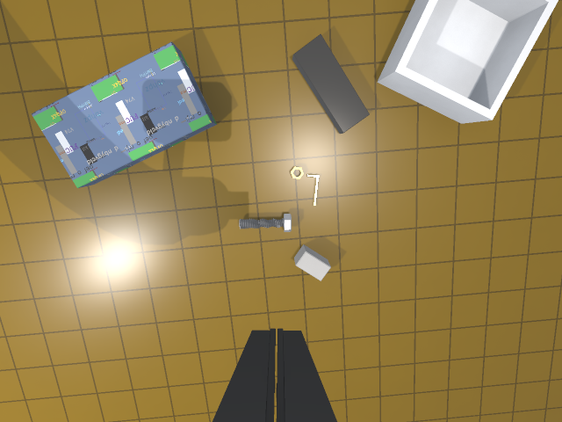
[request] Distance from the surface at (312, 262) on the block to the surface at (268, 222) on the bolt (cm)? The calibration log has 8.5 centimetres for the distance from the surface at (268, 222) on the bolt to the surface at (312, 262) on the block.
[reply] 8.5
